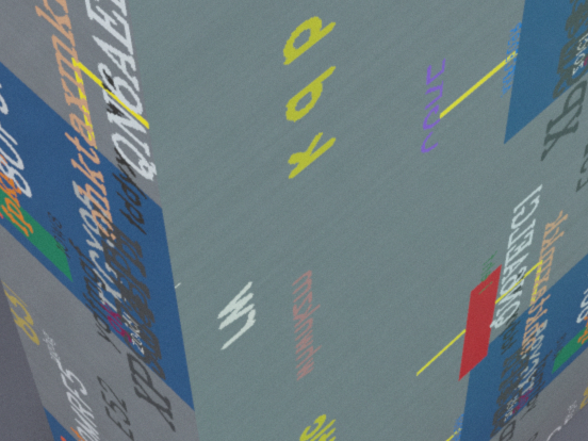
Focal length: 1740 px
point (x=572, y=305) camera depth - 391 mm
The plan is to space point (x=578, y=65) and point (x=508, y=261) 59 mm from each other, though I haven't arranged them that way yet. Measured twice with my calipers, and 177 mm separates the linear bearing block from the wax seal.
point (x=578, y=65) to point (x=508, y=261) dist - 54 mm
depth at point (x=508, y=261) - 335 mm
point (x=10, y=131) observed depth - 247 mm
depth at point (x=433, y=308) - 320 mm
